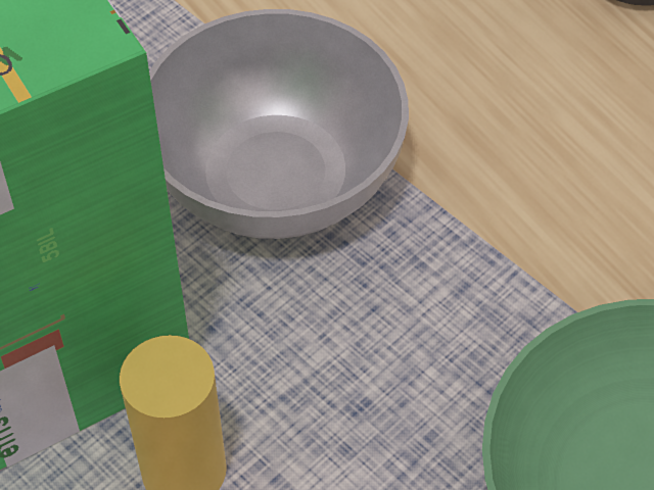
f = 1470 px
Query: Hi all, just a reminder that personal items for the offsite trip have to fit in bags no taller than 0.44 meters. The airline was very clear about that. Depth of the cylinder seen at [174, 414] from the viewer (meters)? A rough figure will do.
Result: Close to 0.53 meters.
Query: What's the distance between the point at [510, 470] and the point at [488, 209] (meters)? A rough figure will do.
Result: I get 0.14 meters.
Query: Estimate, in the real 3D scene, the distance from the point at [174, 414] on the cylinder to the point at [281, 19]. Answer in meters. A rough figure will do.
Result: Straight line: 0.23 meters.
